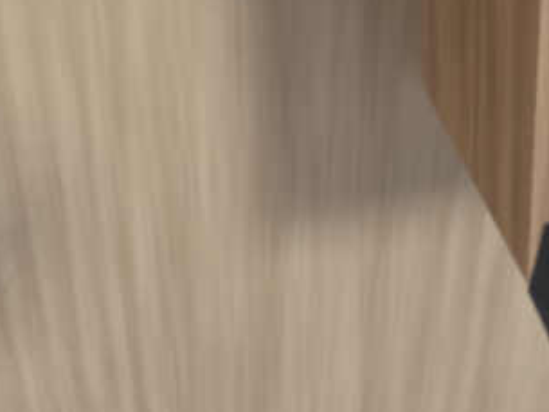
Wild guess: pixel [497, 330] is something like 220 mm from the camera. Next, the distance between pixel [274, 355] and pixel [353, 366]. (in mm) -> Around 25 millimetres, point to point.
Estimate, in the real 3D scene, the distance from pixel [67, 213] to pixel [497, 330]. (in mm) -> Somewhere around 135 millimetres.
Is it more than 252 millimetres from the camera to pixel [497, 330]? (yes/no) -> Yes.
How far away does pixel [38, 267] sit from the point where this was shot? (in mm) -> 269 millimetres.
